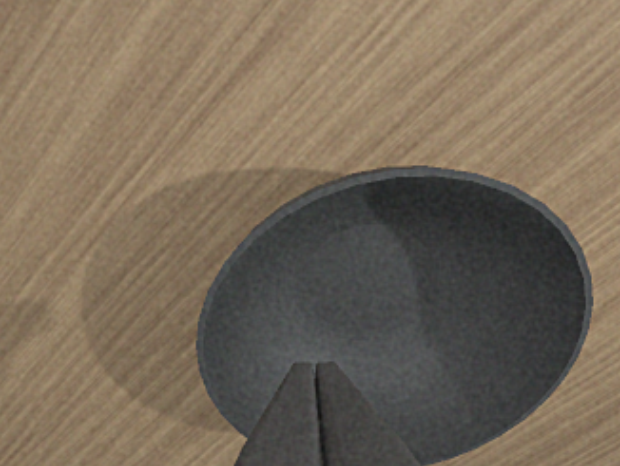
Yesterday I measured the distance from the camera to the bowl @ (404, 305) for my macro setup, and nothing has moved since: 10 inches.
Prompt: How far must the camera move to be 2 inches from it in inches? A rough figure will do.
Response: 8 inches

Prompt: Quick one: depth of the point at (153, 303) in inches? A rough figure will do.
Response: 10 inches

